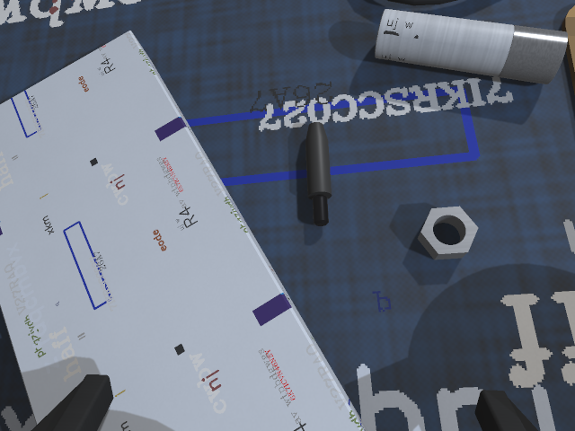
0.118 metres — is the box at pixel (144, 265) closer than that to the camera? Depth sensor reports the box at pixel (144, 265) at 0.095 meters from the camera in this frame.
Yes.
